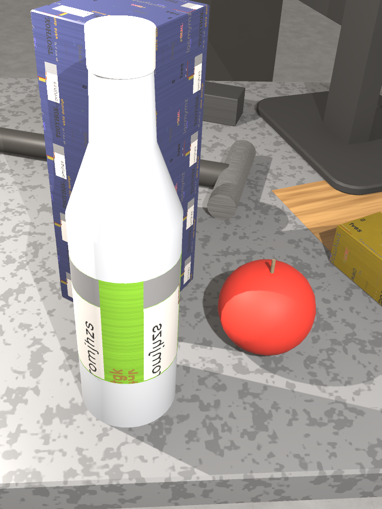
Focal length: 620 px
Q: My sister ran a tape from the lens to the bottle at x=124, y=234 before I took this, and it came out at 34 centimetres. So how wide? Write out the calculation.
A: Depth ~ 34.0 cm (given)
Edges: (65, 221), (182, 221)
Size in the image = 182 - 65 = 117 px
Actual size = depth * size in the image / focal length = 34.0 * 117 / 620 = 6.4 cm
